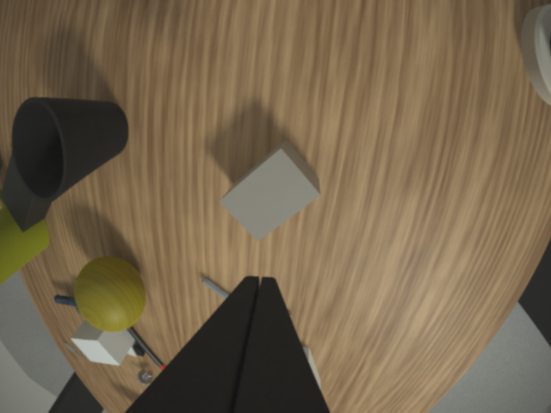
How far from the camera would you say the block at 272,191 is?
Close to 159 millimetres.
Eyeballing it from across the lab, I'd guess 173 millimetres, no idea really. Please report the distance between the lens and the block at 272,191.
Approximately 159 millimetres.
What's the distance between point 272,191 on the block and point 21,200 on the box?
~252 millimetres
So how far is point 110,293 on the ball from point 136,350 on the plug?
Roughly 163 millimetres.
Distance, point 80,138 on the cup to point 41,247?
Approximately 220 millimetres.
